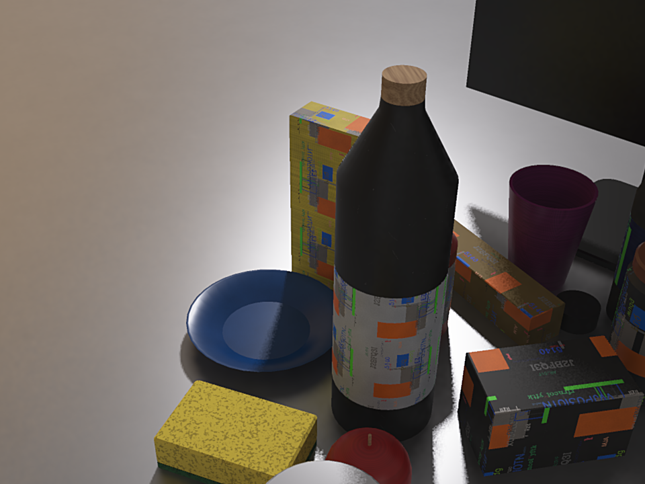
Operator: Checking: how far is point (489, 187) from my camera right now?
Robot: About 104.7 cm from the camera.
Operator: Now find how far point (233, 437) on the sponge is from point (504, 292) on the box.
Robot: About 30.1 cm apart.
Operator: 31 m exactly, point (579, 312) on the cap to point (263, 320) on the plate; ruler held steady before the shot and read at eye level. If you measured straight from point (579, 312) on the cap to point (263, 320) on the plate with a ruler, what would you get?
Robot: Roughly 30.6 cm. The 31 m figure must have the wrong number or unit.
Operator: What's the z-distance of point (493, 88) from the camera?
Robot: Depth: 100.1 cm.
